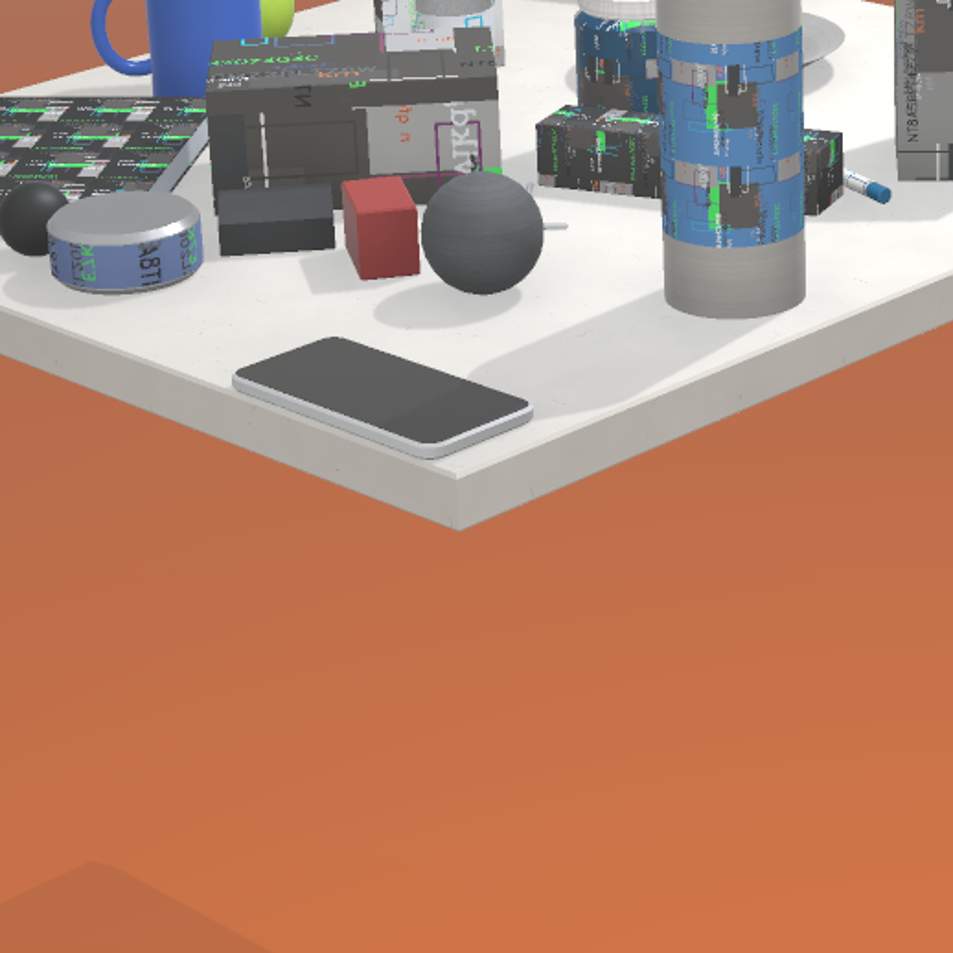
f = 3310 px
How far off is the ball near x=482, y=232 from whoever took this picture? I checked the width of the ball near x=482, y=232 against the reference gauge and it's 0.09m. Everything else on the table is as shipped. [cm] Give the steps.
Physical size ≈ 9.0 cm (as stated)
Edge pixels: (422, 232), (543, 232)
Apparent size = 543 - 422 = 121 px
Distance = focal length · physical size / apparent size = 3310 · 9.0 / 121 = 246.2 cm
